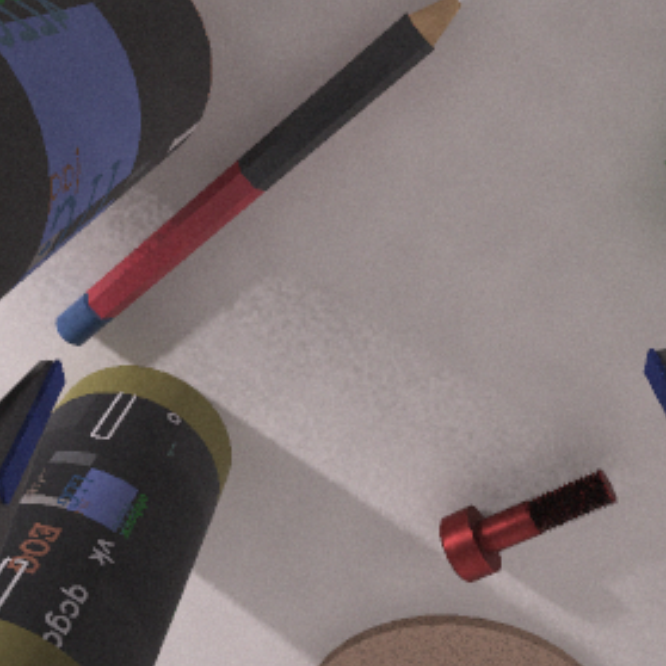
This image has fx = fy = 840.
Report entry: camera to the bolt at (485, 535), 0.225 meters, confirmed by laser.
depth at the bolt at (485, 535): 0.225 meters
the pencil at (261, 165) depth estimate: 0.191 meters
